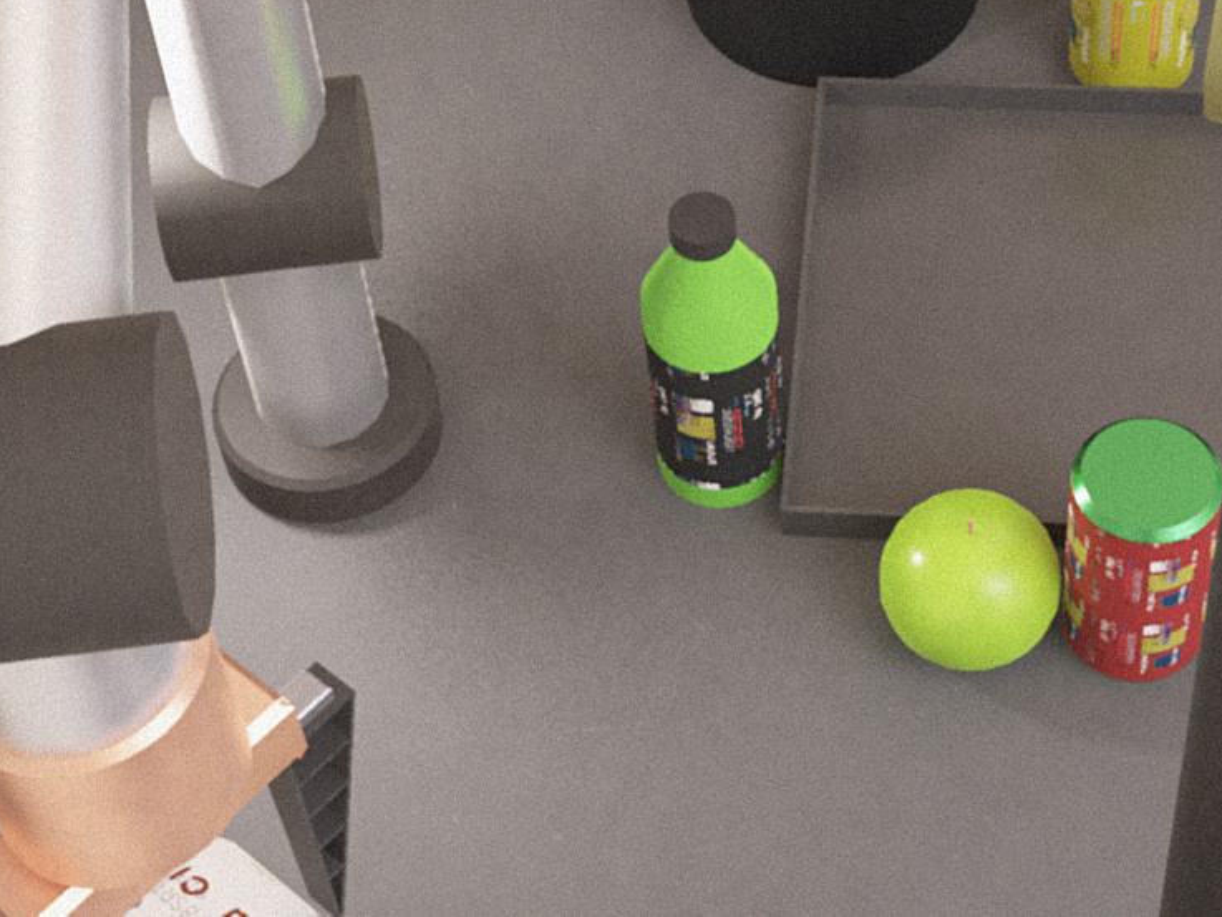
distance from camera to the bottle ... 4.4 feet
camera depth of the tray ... 4.9 feet
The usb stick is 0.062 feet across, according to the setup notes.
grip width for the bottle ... 0.2 feet
